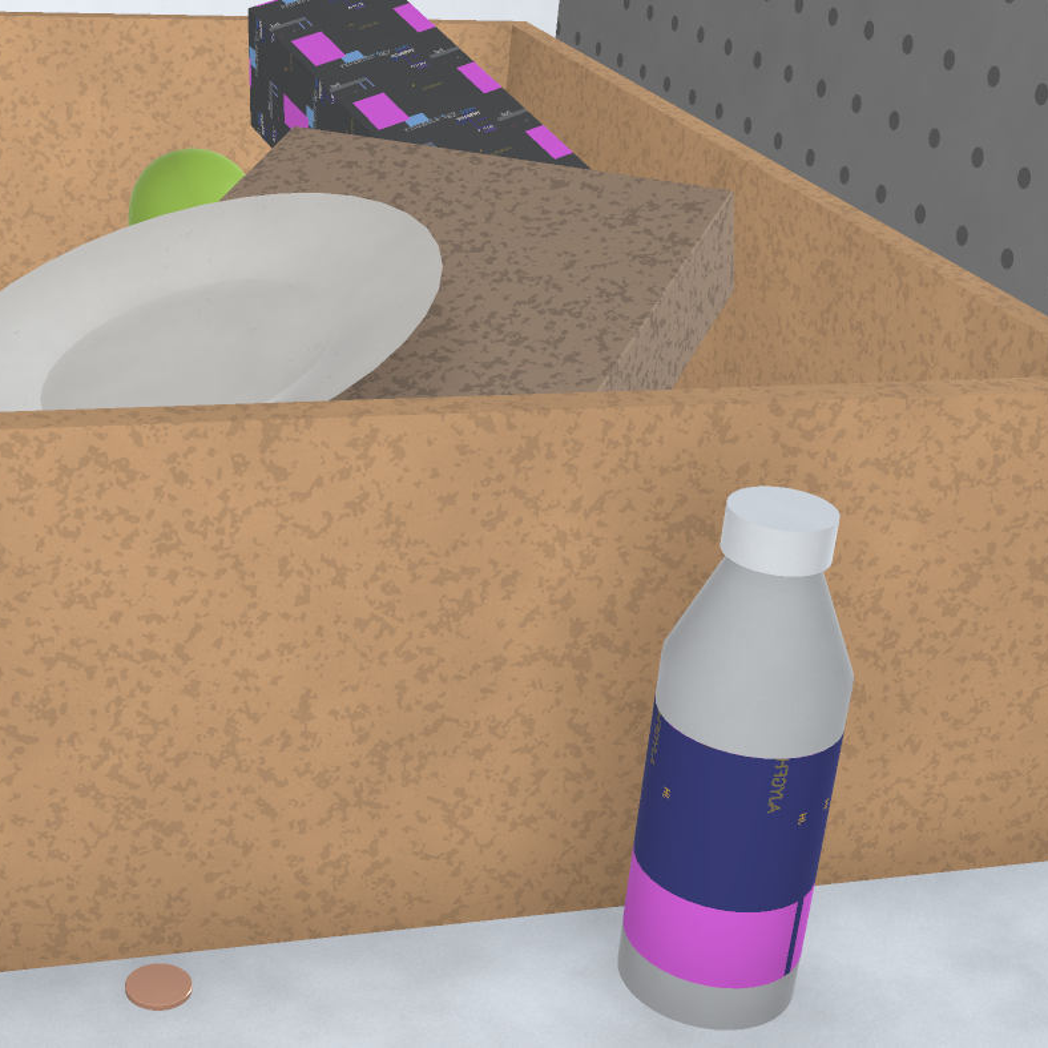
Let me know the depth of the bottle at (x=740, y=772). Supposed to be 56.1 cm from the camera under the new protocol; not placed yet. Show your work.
Actual size ≈ 5.2 cm
Edges: (649, 740), (836, 774)
Size in the image = √((836 - 649)² + (774 - 740)²) = 190 px
Focal length ≈ 1900 px
Distance from the camera = focal length · actual size / size in the image = 1900 · 5.2 / 190 = 52.0 cm
